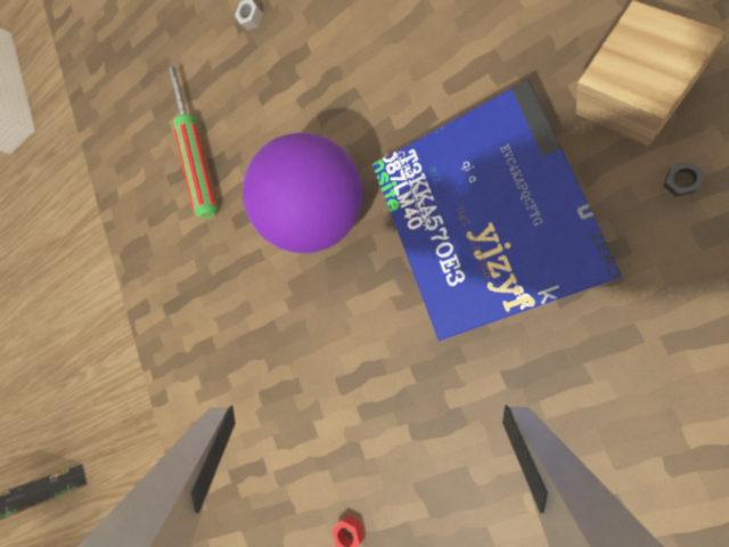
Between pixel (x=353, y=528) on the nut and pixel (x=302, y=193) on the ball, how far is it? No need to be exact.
19 centimetres
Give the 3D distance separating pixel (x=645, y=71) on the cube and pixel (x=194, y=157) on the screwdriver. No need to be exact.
27 centimetres
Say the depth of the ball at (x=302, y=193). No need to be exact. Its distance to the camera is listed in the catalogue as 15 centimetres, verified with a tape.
15 centimetres
